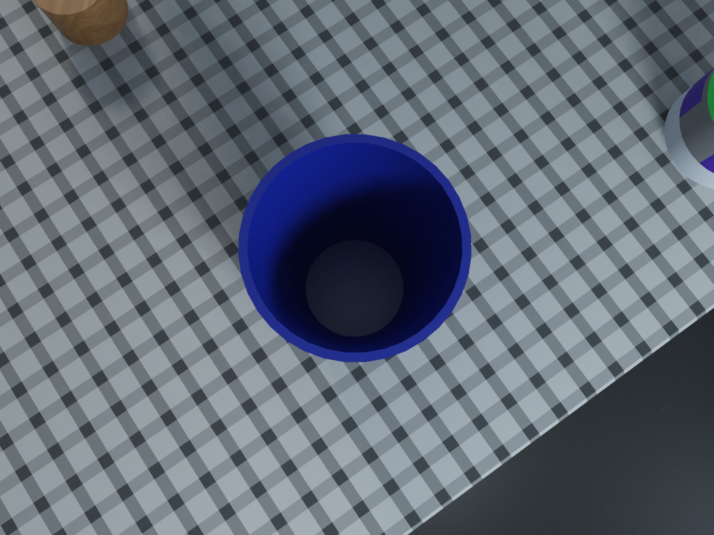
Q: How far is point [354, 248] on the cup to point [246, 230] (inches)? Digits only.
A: 4.2
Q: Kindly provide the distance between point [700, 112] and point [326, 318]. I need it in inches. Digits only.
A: 7.7
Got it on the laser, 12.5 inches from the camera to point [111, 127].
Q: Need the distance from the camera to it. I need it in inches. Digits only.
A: 12.5
